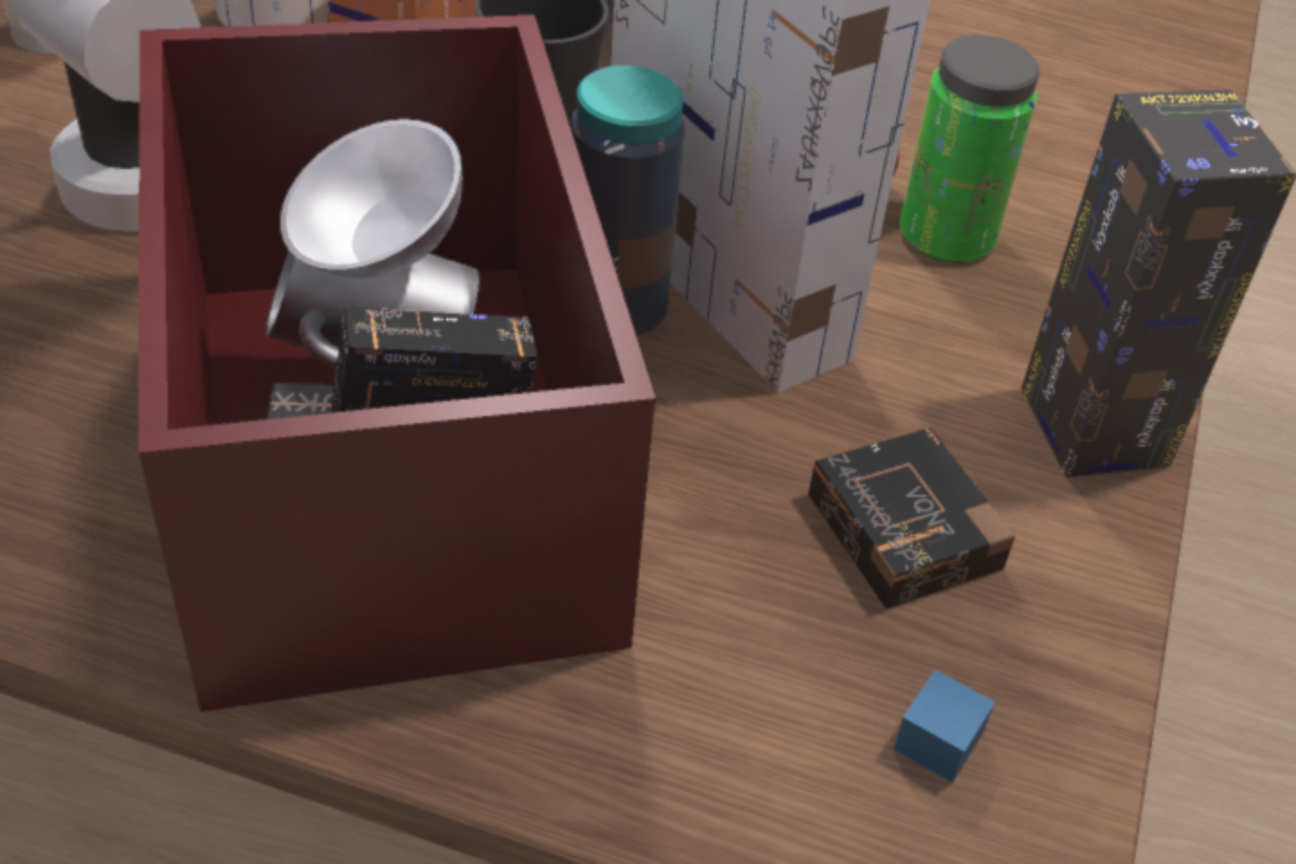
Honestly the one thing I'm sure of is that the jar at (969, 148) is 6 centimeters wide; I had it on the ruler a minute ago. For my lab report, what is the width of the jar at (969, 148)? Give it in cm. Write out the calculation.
Physical span = 6.0 cm (from the question)
No estimate is needed, so the answer is 6.0 cm.
